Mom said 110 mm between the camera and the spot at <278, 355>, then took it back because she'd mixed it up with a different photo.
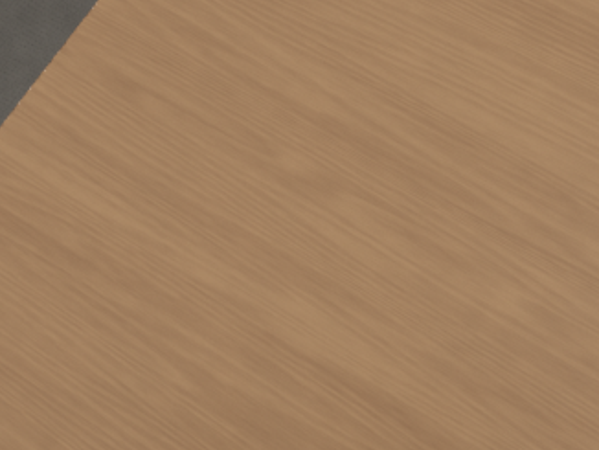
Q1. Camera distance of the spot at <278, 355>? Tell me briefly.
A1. The range from the camera to the spot at <278, 355> is 265 mm.

